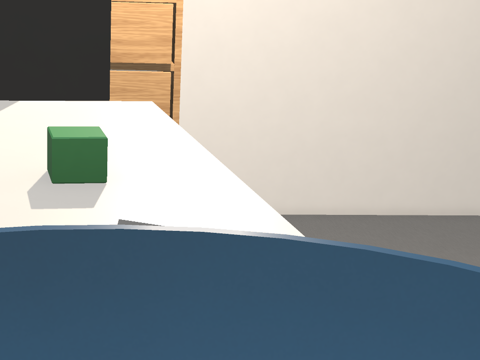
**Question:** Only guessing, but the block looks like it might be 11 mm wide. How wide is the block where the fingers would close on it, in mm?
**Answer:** 25 mm

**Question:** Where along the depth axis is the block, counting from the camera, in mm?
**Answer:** 414 mm

